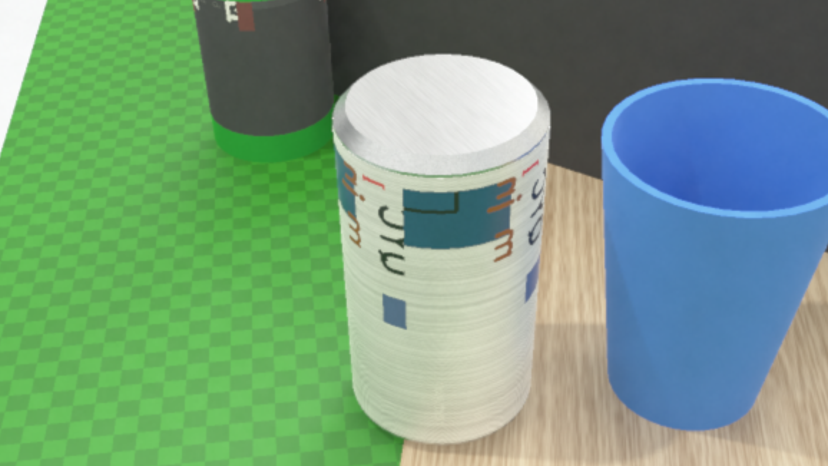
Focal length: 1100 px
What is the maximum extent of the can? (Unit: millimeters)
The longest visible dimension of the can is 132 mm.
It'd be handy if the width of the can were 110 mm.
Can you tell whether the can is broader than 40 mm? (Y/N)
Y
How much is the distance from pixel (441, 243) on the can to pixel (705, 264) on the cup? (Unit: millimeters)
Measured in 3D, the distance from pixel (441, 243) on the can to pixel (705, 264) on the cup is 80 mm.
